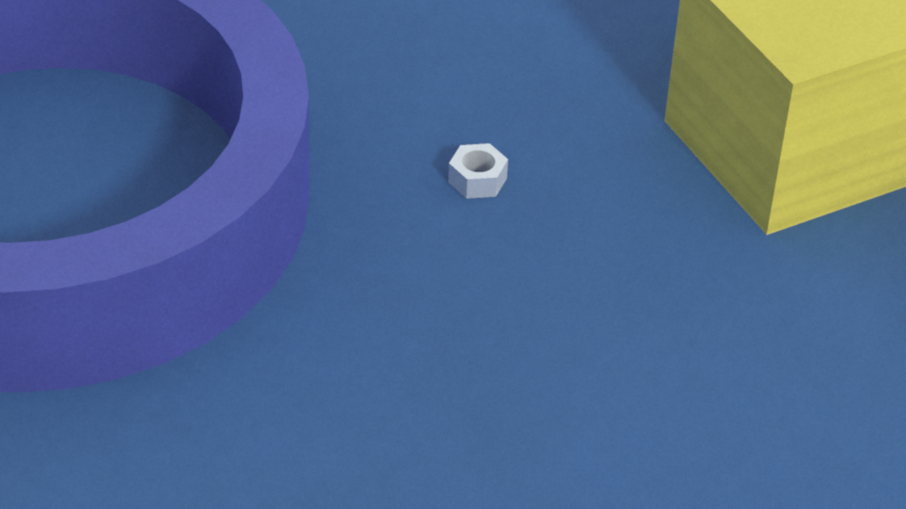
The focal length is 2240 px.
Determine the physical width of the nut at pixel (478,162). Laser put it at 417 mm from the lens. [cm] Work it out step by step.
Distance ~ 41.7 cm, as given
Endpoints: (449, 171), (506, 171)
Size in pixels = 506 - 449 = 57 px
True size = distance * size in pixels / focal length = 41.7 * 57 / 2240 = 1.1 cm
